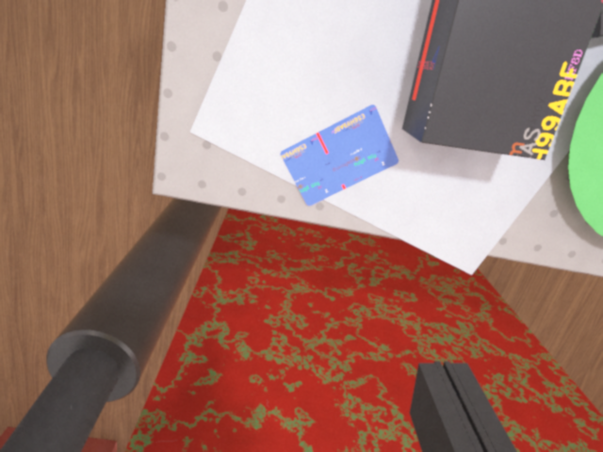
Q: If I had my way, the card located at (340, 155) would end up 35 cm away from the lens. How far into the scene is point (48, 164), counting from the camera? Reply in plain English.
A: Estimated at 116.4 cm.
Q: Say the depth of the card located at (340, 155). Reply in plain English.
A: About 34.1 cm.
